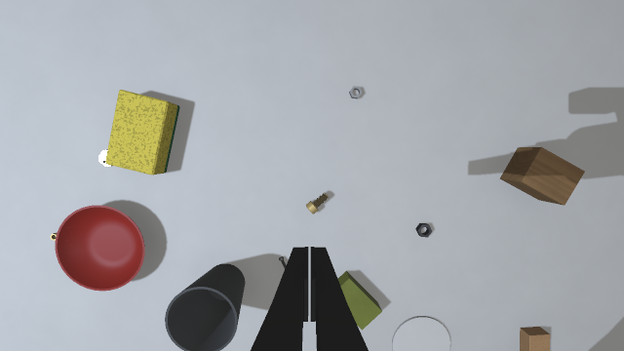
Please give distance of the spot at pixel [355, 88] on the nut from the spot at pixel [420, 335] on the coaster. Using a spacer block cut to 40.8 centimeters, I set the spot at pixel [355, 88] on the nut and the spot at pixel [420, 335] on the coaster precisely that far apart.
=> Straight line: 40.8 centimeters.
